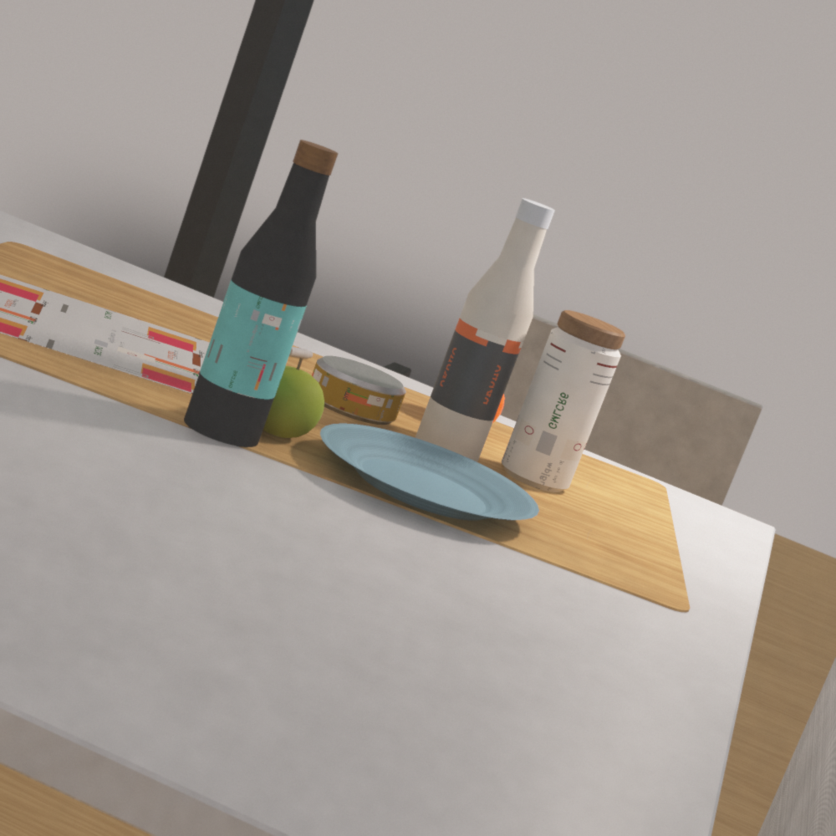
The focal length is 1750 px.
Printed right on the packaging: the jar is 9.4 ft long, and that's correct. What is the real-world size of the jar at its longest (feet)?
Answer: 9.4 ft can't be right. It looks like about 0.5 ft.
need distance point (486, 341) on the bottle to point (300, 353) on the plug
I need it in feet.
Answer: Just about 0.8 ft.
